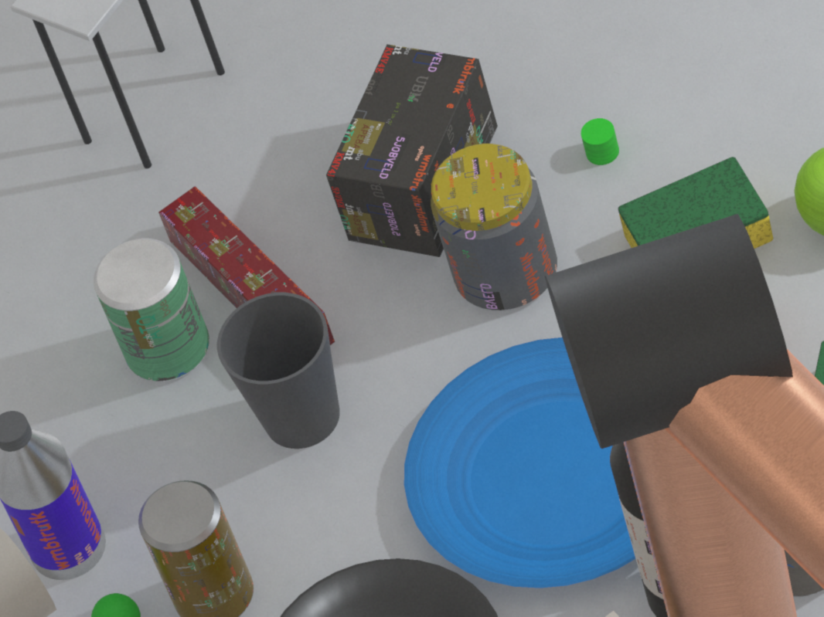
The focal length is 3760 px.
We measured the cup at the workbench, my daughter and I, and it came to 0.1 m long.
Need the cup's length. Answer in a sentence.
I'll go with the given 0.1 m.
